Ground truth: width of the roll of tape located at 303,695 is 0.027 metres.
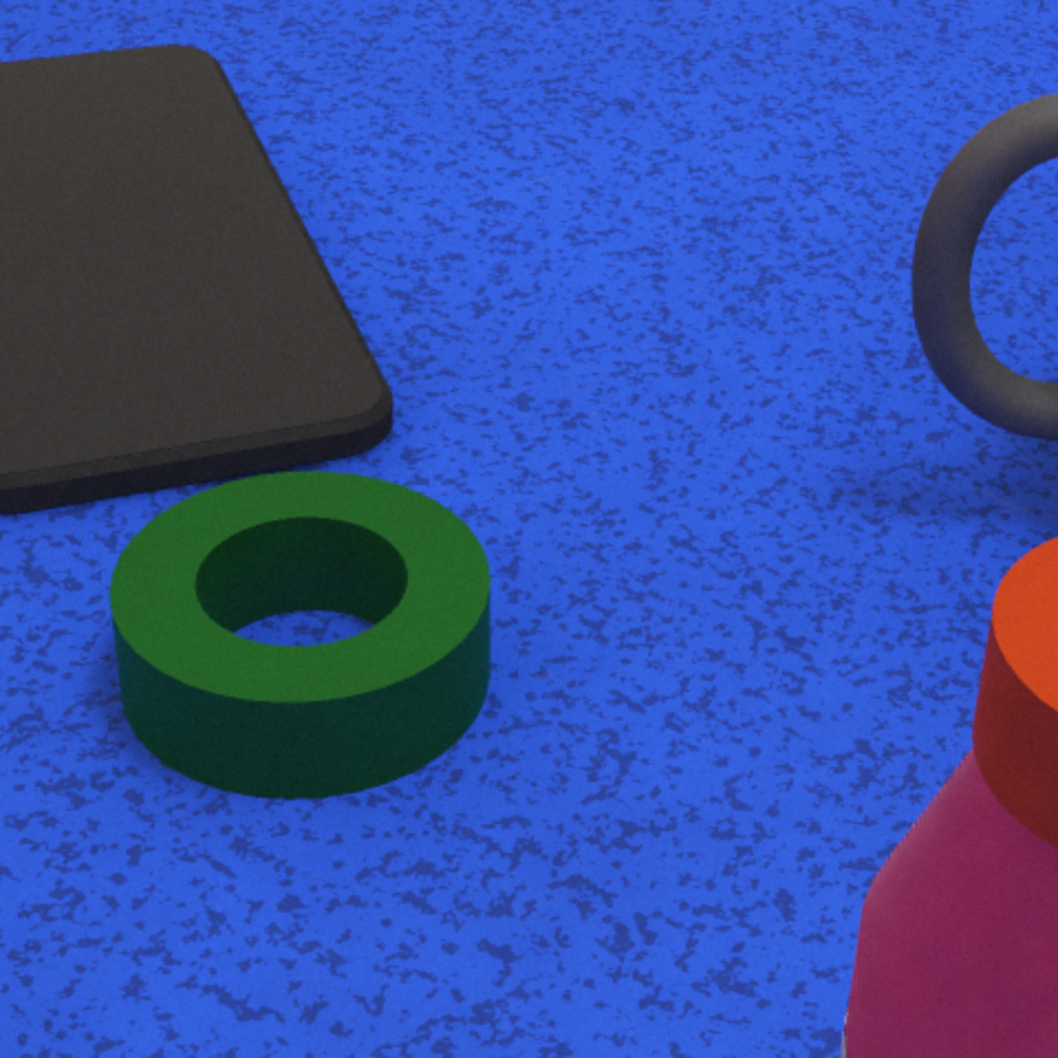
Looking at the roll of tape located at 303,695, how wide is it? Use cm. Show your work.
Actual span ≈ 2.7 cm (your figure)
Answer: 2.7 cm
